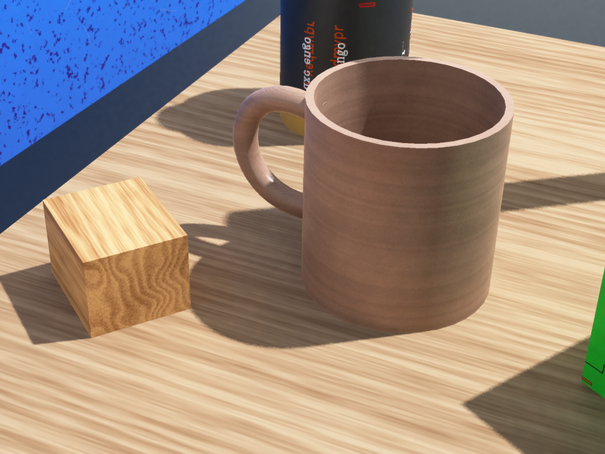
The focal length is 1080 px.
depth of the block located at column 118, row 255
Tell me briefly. Maybe 37.3 cm.
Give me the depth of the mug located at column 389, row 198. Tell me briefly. 36.2 cm, roughly.
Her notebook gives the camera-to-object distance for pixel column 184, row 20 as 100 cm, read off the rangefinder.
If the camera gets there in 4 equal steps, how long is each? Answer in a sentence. It works out to 25 cm.
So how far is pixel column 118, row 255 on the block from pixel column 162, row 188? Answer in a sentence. It comes to 10.3 cm.
